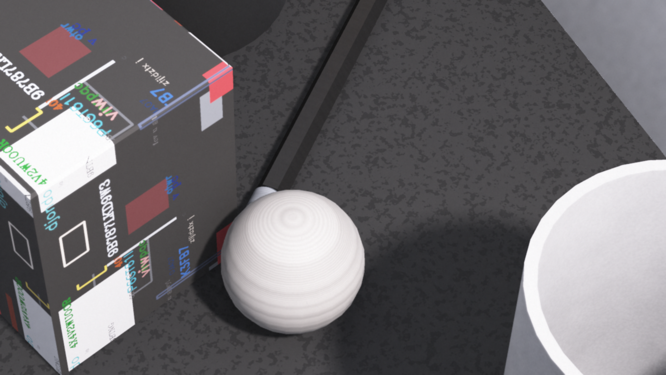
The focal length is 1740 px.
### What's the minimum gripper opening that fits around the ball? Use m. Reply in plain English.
Looks like 0.039m.

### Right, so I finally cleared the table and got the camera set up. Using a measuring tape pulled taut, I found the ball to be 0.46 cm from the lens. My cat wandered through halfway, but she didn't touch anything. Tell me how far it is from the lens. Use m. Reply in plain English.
That 0.46 cm doesn't fit this picture. I'd estimate 0.46m.

